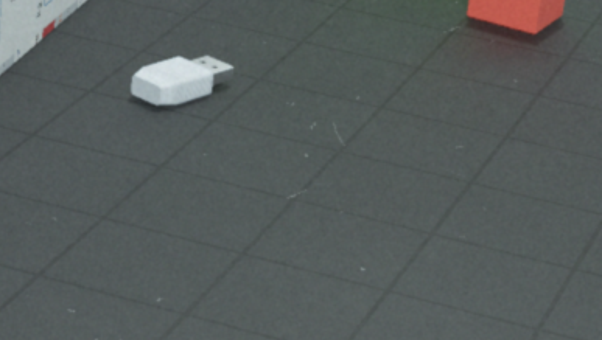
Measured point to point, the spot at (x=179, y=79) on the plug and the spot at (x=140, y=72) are 13 millimetres apart.
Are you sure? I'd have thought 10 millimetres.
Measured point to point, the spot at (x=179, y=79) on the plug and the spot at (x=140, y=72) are 13 millimetres apart.
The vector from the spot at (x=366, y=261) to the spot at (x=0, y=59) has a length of 158 millimetres.
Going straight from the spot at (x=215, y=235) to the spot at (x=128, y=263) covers 32 millimetres.
